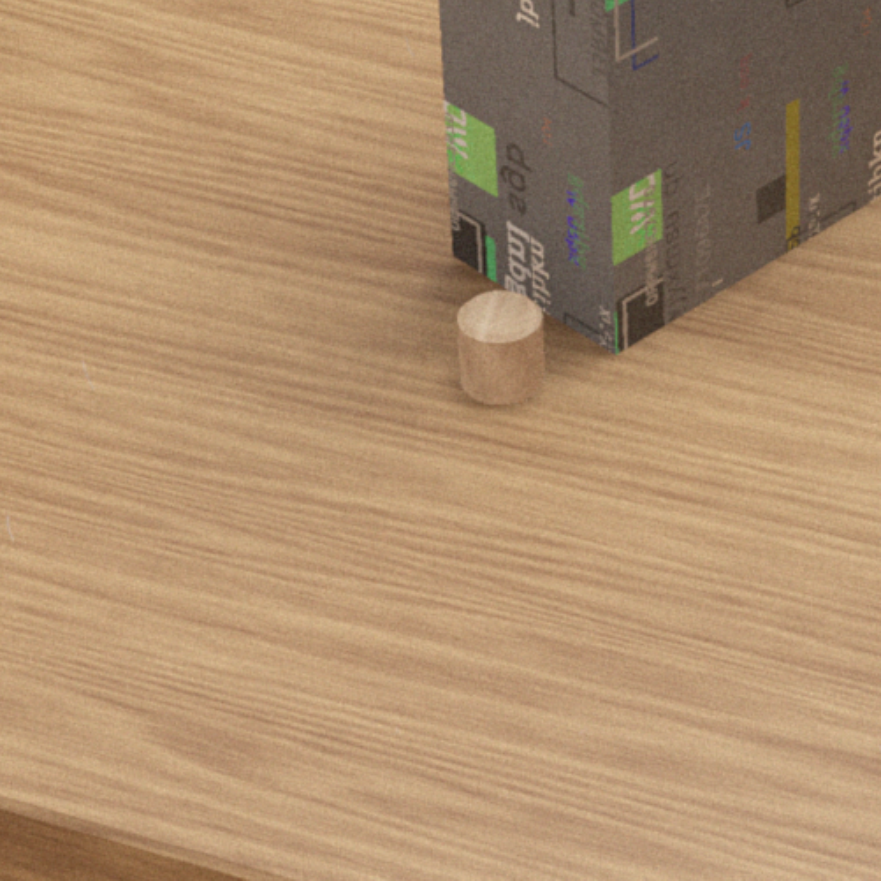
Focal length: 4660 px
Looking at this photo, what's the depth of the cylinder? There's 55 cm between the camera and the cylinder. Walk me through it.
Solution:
Depth ≈ 55.0 cm (your figure)
There's nothing to calculate: the depth is 55.0 cm.
